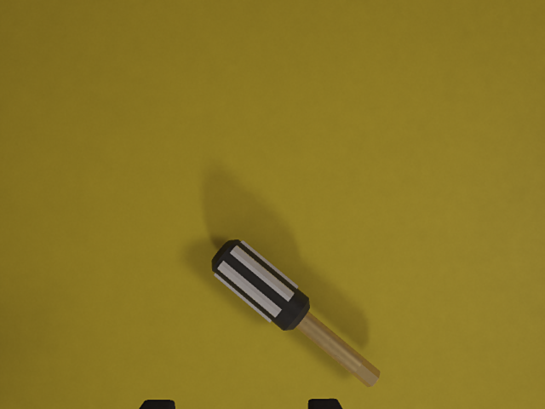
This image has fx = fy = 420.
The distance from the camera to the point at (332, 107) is 20.8 cm.
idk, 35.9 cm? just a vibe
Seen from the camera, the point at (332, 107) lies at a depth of 20.8 cm.
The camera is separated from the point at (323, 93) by 20.9 cm.
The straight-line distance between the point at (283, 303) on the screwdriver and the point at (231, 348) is 4.2 cm.
